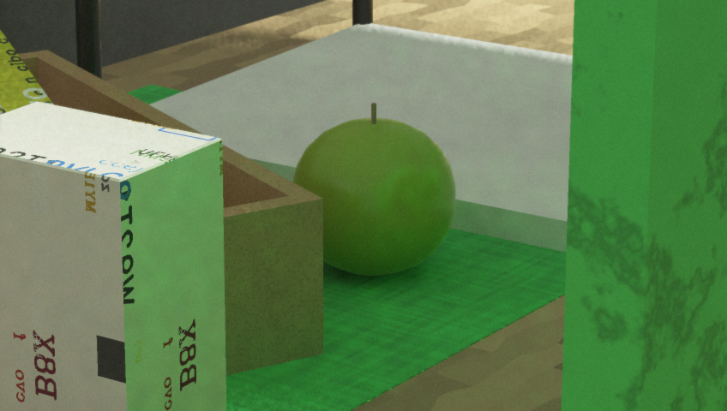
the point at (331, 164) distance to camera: 117.8 cm.
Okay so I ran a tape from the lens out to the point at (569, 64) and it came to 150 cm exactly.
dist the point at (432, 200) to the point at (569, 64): 36.4 cm.
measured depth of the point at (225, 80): 146.2 cm.
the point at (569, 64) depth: 150 cm.
